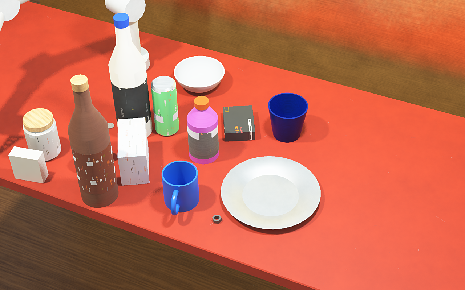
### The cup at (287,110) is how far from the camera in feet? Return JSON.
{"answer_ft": 5.7}

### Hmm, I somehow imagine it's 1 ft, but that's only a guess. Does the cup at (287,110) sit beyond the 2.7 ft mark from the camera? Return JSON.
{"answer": true}

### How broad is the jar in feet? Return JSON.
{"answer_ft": 0.2}

